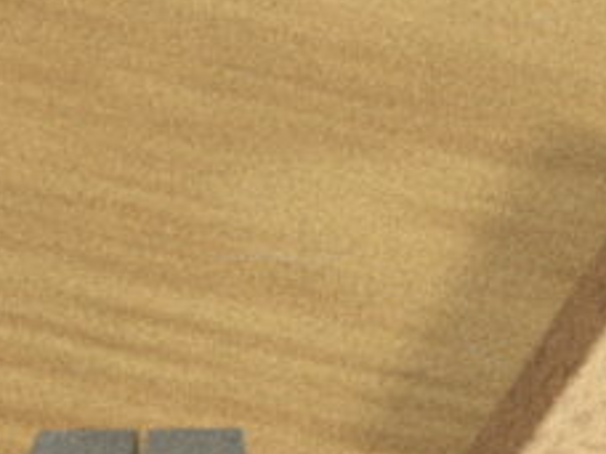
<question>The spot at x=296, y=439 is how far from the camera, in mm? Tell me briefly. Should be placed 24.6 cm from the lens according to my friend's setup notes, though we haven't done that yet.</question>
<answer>Close to 305 millimeters.</answer>
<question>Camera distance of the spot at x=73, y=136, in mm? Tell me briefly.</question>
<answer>Looks like 267 millimeters.</answer>
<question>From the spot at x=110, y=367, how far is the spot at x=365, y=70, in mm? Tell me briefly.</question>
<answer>Around 94 millimeters, point to point.</answer>
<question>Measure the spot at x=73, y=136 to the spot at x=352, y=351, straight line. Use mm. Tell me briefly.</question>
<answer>They're about 81 millimeters apart.</answer>
